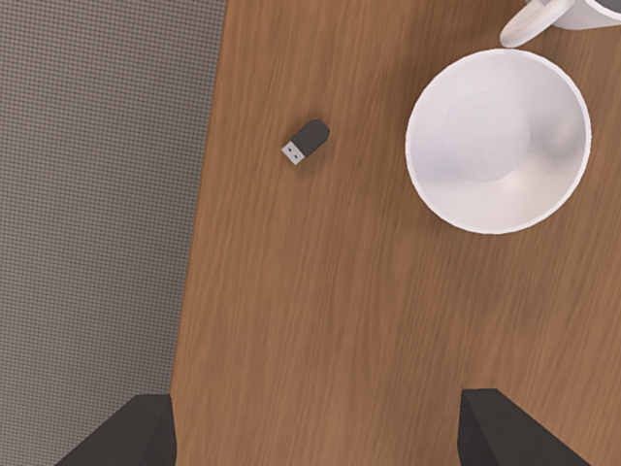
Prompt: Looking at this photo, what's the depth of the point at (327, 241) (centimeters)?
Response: The camera is 48.5 cm from the point at (327, 241).

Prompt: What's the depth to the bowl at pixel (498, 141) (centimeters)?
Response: Its depth is about 46.1 cm.

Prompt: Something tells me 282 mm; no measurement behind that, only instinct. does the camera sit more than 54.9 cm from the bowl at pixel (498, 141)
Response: Nope

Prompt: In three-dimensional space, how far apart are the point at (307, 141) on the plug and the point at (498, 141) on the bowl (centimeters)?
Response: The distance is about 12.9 cm.

